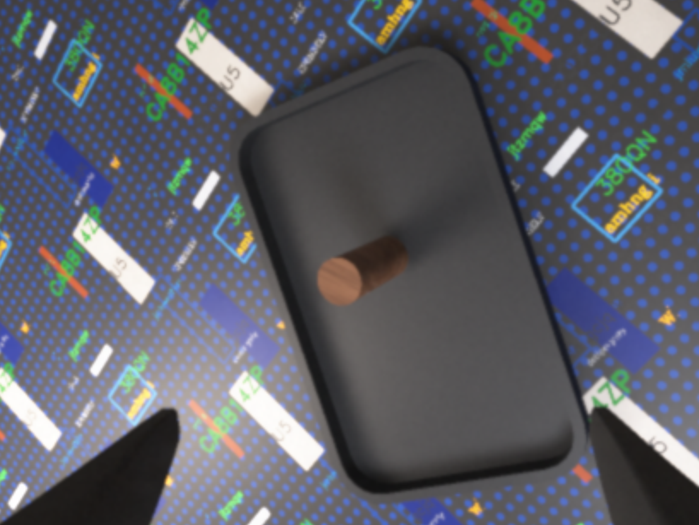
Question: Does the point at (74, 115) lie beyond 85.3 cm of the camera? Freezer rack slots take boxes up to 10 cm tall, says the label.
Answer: Nope.

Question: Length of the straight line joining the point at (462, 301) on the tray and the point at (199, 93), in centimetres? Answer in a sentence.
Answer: Measured point to point, the point at (462, 301) on the tray and the point at (199, 93) are 22.7 cm apart.

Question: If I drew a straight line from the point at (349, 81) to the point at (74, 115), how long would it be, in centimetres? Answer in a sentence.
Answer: Taking depth into account, the point at (349, 81) and the point at (74, 115) are 23.6 cm apart.

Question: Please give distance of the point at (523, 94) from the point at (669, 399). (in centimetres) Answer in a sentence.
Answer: Between the point at (523, 94) and the point at (669, 399), the distance is 18.9 cm.

